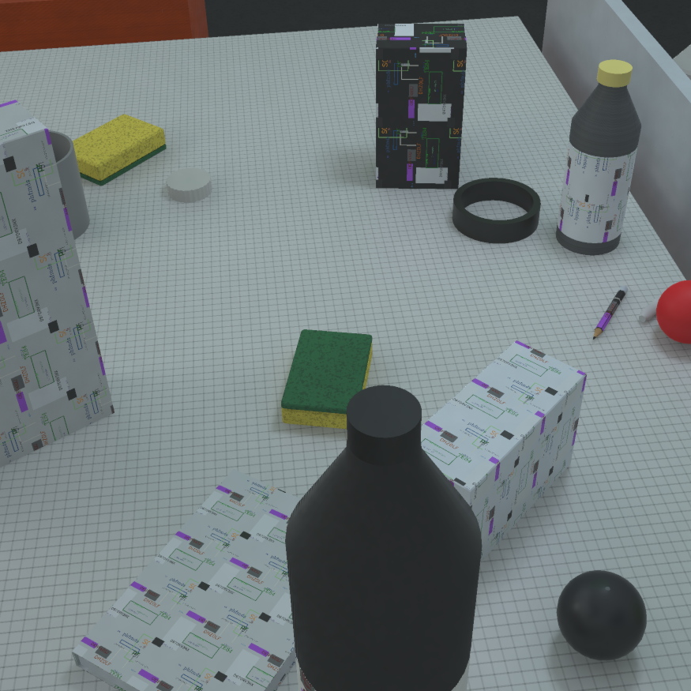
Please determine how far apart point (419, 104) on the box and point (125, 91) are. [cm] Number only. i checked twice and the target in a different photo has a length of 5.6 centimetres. 46.6
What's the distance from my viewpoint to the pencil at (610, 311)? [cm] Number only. 92.5
